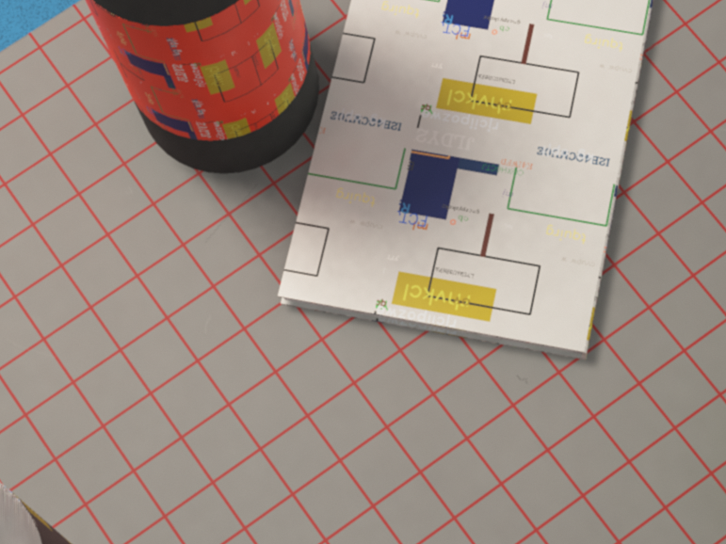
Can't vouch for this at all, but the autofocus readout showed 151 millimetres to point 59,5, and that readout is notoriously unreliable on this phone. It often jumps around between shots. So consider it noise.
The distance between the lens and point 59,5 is 1686 millimetres.
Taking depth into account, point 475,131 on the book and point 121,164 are 171 millimetres apart.
